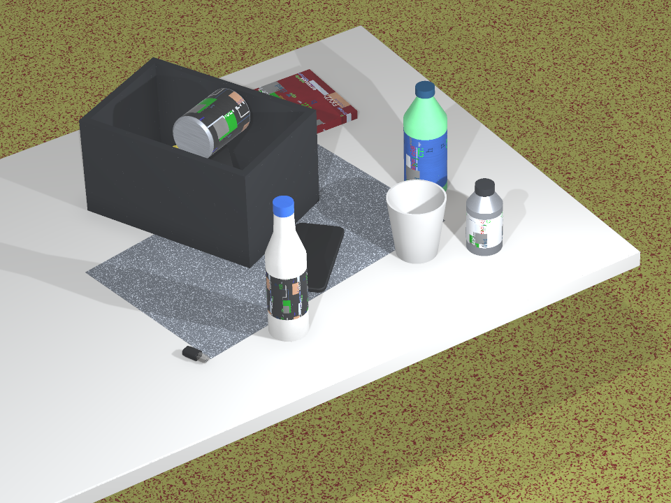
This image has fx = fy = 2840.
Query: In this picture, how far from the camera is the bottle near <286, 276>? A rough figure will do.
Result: About 4.1 m.
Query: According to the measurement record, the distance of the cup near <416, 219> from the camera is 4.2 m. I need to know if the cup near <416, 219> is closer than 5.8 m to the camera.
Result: Yes.
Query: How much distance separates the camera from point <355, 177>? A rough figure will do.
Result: About 4.4 m.
